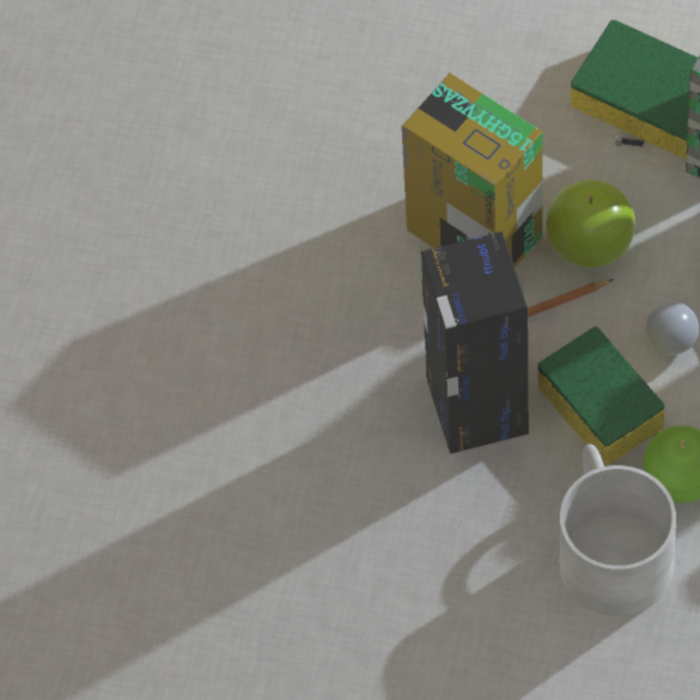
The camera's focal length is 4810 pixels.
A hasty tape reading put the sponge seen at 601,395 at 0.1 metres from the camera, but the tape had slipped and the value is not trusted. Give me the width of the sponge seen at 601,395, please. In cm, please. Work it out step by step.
Distance ≈ 377.2 cm
Opposite edges: (569, 422), (632, 368)
Size in the image = sqrt((632 - 569)^2 + (422 - 368)^2) = 83 px
True size = distance * size in the image / focal length = 377.2 * 83 / 4810 = 6.5 cm
